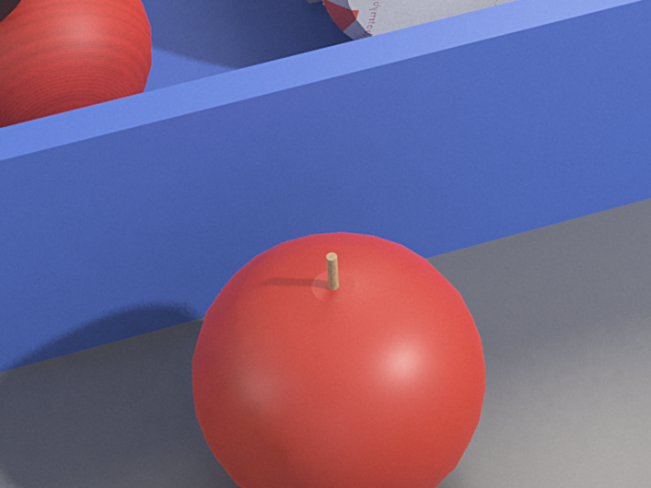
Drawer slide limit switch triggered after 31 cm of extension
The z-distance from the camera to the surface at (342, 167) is 59.2 cm.
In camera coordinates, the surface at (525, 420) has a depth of 58.7 cm.
